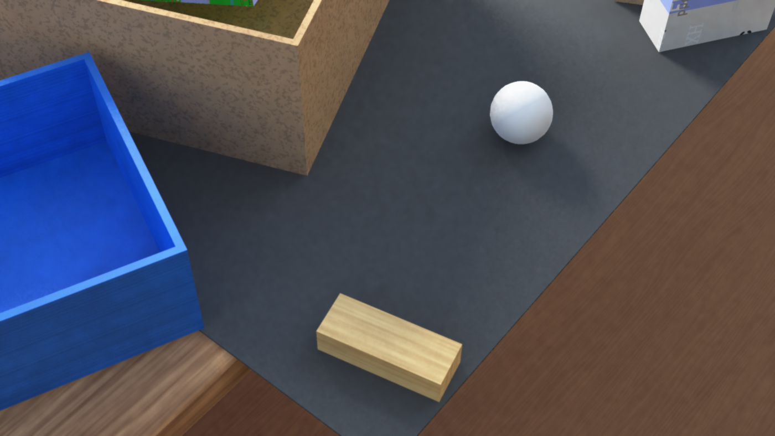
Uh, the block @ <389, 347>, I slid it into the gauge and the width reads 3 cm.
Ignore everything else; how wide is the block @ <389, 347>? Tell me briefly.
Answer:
3 cm
